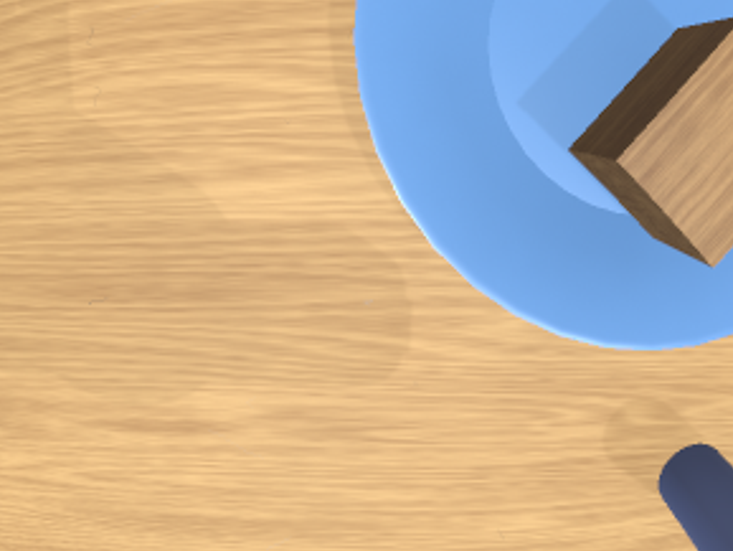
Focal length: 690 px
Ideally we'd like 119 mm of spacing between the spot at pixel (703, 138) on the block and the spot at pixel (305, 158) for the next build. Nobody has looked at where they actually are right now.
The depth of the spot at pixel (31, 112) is 186 mm.
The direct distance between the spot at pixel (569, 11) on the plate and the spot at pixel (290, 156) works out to 88 mm.
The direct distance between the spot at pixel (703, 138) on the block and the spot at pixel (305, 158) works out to 105 mm.
